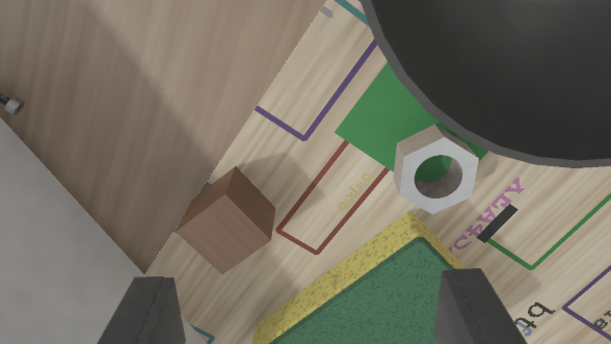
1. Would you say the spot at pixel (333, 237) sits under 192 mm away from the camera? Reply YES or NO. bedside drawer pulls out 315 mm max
NO.
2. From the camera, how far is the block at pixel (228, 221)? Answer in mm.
193 mm.
